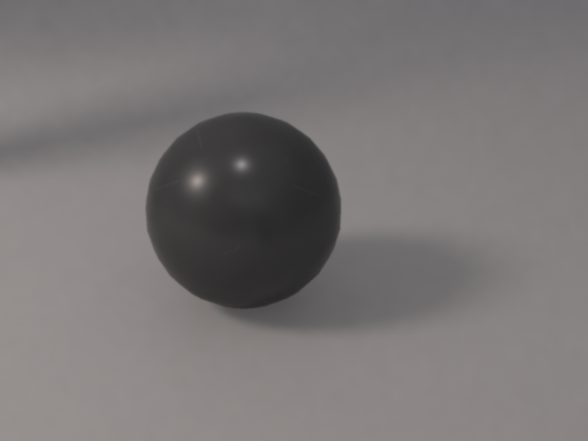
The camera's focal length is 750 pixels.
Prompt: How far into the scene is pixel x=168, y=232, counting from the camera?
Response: Pixel x=168, y=232 sits about 23.3 centimeters away.

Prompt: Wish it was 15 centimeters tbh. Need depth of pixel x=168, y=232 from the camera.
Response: Estimated at 23.3 centimeters.

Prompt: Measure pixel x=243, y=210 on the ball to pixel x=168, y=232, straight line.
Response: Close to 2.7 centimeters.

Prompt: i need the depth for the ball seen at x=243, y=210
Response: Depth: 22.3 centimeters.

